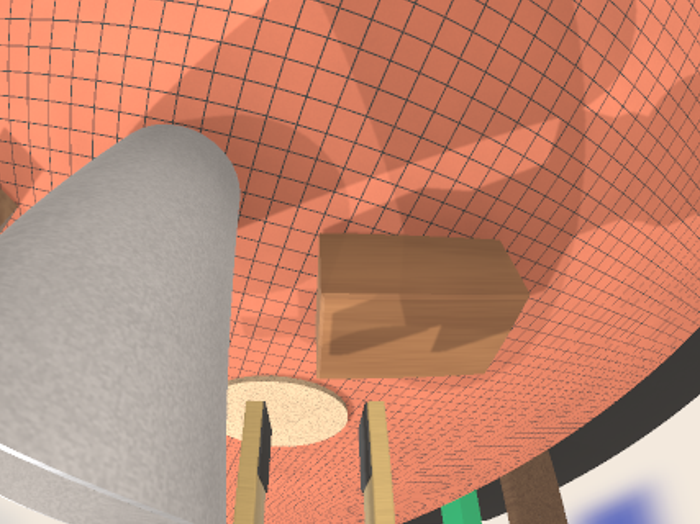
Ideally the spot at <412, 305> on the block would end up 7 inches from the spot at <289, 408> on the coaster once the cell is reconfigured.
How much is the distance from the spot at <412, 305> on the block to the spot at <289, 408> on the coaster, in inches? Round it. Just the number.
6
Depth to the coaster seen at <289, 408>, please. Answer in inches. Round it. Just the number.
9
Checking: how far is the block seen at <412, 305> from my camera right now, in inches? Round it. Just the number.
5
